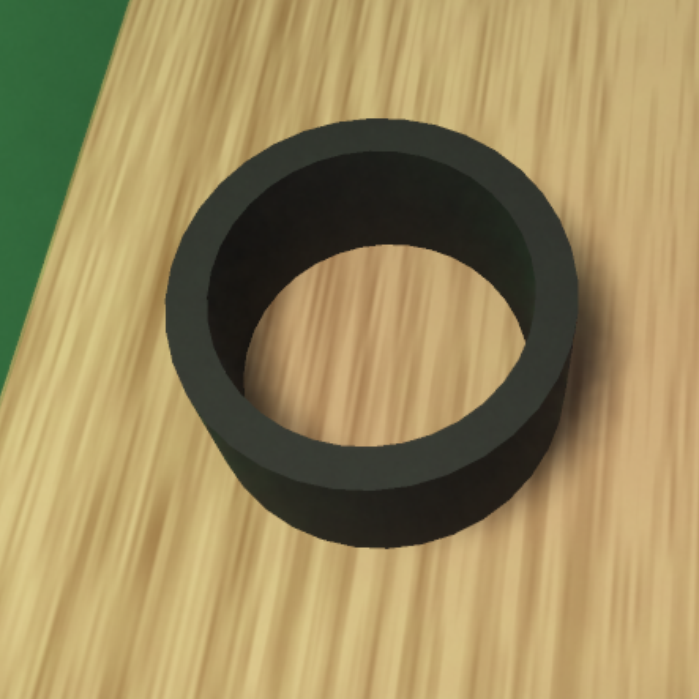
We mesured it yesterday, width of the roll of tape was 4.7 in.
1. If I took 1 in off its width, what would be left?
3.7 in
